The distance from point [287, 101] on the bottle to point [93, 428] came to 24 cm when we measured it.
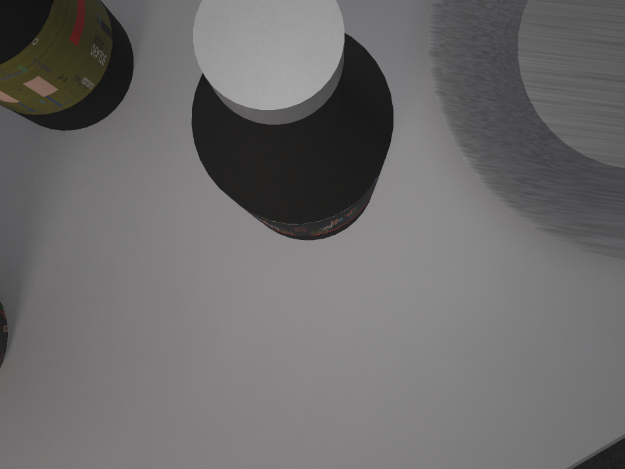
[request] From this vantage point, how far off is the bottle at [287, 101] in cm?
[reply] 16.4 cm.
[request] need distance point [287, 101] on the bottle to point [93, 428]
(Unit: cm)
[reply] 24 cm.
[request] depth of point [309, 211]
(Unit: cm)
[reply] 24.3 cm.
